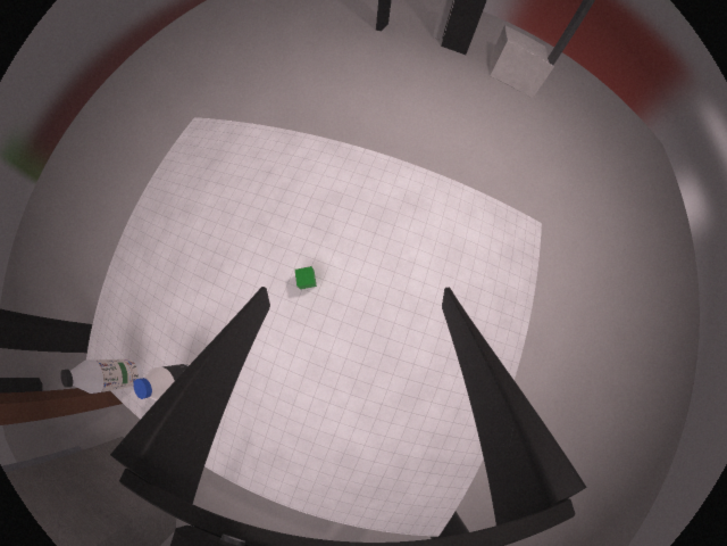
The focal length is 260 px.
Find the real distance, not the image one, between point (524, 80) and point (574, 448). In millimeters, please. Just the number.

2619

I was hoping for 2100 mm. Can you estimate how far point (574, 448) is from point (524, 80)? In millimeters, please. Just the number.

2619

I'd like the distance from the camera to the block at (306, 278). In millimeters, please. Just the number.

398

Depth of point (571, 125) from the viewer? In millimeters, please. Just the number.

1435

